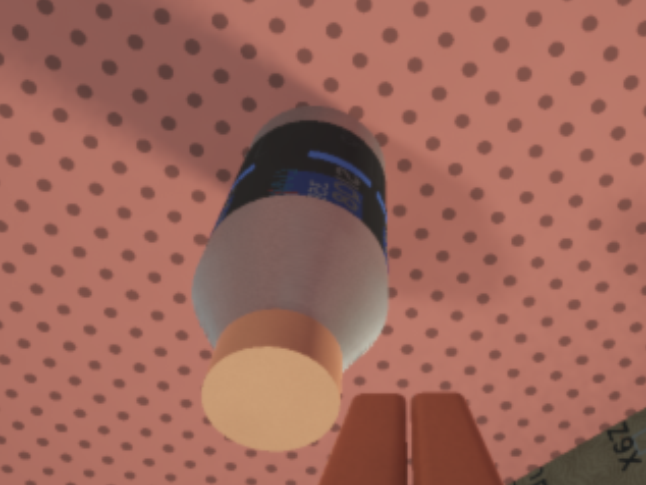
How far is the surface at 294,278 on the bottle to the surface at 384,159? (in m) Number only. 0.099
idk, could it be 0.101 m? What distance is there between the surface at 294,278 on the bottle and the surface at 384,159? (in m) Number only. 0.099
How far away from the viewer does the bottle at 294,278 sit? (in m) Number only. 0.161
